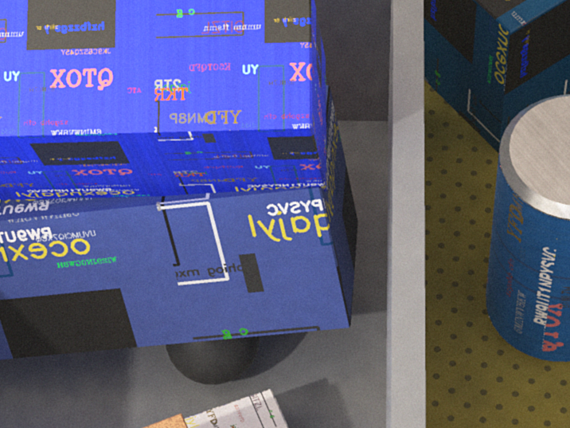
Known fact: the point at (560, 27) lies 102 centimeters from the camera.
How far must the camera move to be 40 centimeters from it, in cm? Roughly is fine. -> 62 centimeters
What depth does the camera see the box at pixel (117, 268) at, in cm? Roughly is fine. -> approximately 93 centimeters
